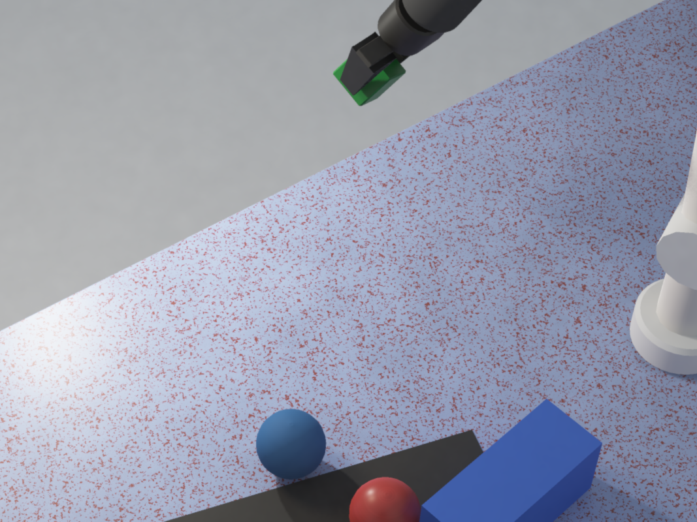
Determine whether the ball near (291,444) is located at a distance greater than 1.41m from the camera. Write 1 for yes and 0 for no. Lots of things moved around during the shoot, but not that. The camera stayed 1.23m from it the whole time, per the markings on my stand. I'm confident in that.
0
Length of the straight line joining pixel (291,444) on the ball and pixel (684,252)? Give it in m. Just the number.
0.29
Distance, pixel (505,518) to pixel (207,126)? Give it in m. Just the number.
1.06
